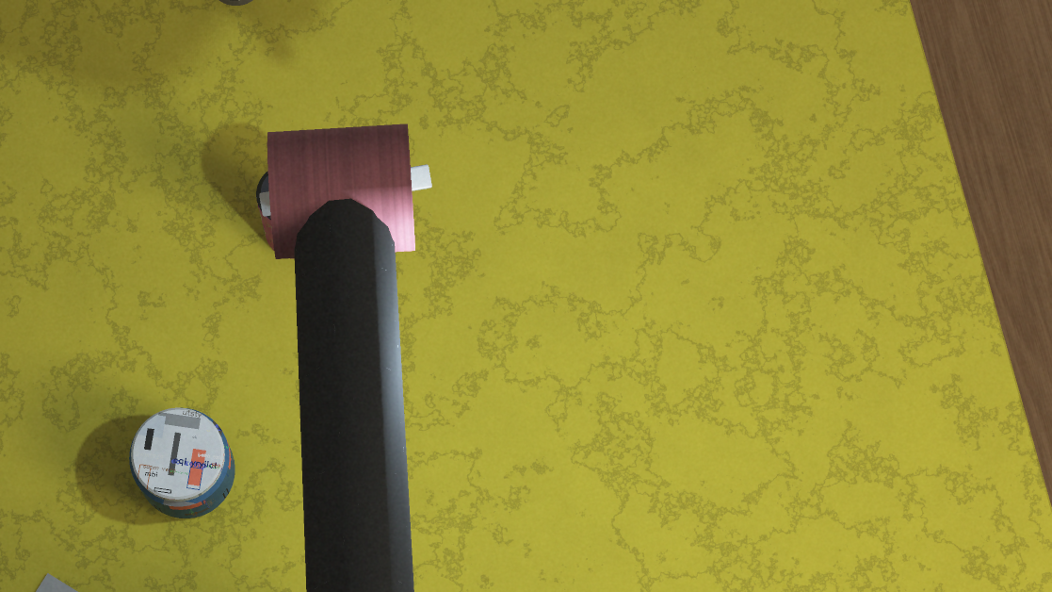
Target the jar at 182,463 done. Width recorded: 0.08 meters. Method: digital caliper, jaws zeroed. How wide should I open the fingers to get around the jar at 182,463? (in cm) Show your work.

Real size ≈ 8.0 cm (from the question)
There's nothing to calculate: the width is 8.0 cm.
